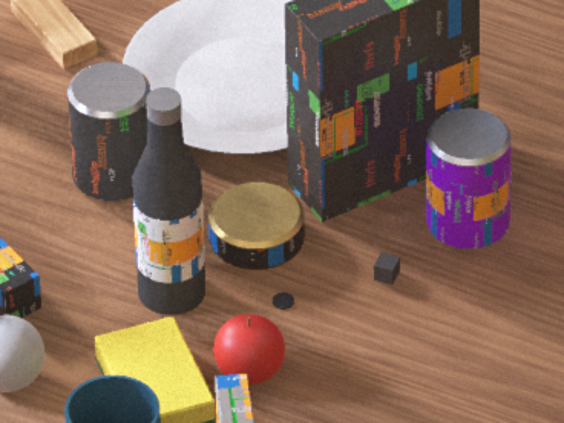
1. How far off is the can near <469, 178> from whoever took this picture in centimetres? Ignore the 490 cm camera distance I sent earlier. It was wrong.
approximately 504 cm
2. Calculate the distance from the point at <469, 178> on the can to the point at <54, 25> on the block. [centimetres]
approximately 48 cm
